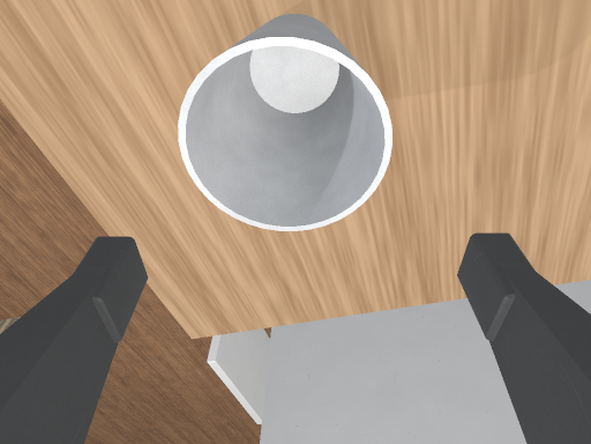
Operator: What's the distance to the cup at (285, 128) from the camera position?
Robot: Approximately 23.6 cm.
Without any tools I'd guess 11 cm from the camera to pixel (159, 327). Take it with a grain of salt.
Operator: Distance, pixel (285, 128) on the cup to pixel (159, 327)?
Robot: Approximately 180.1 cm.
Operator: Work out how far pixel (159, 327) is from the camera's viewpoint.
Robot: Approximately 182.2 cm.
